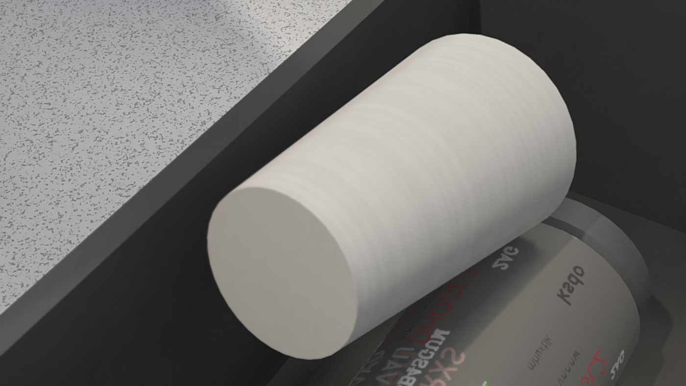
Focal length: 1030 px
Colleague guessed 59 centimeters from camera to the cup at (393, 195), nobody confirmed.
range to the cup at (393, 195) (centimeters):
25.3
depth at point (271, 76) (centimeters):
31.9
